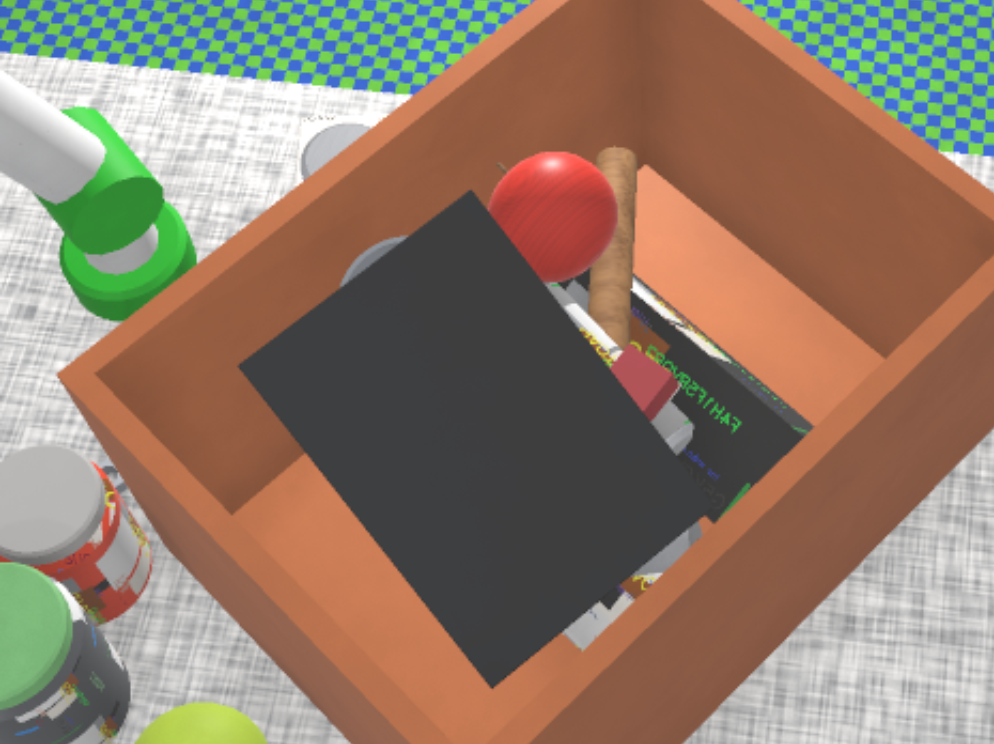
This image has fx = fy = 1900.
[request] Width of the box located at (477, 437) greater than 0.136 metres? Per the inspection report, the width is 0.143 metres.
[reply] yes
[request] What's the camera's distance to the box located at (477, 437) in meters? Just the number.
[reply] 0.953
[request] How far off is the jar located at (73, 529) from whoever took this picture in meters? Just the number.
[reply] 1.125
